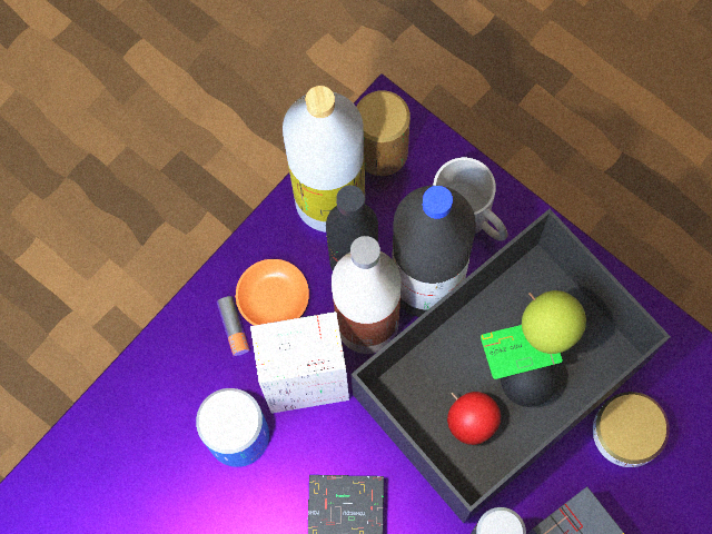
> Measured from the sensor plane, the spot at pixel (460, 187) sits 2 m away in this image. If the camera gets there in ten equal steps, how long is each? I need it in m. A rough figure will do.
Going by the figure you gave, it's 0.2 m.
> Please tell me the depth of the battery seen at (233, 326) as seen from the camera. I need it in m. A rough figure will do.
Along the camera's viewing axis, the battery seen at (233, 326) is 1.9 m out.
